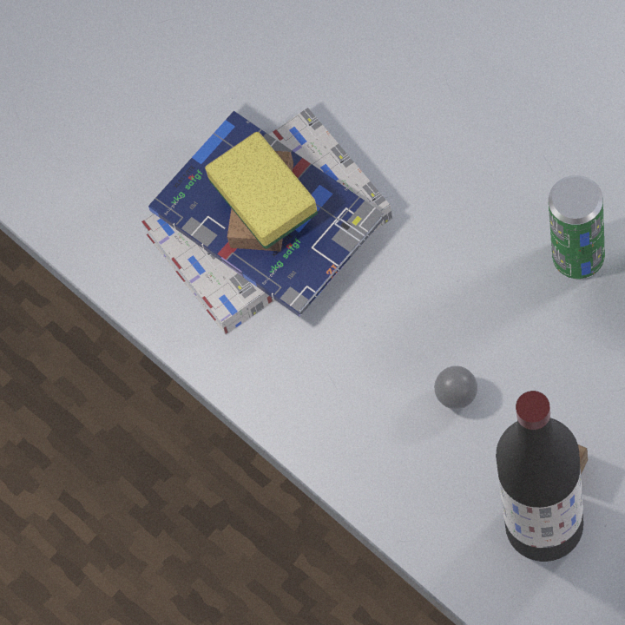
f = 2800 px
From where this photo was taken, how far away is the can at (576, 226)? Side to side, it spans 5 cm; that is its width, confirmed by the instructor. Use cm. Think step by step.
True size = 5.0 cm (your figure)
Opposite edges: (550, 228), (603, 226)
Apparent size = sqrt((603 - 550)^2 + (228 - 226)^2) = 53 px
Depth = focal length * true size / apparent size = 2800 * 5.0 / 53 = 264.2 cm
